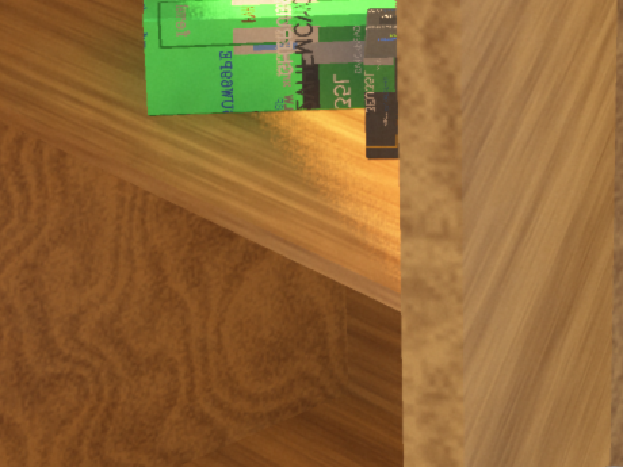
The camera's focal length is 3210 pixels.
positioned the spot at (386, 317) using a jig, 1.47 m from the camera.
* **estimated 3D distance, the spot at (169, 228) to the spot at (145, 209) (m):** 0.02
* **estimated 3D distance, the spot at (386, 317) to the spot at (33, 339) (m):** 0.18
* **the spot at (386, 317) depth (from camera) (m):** 1.47
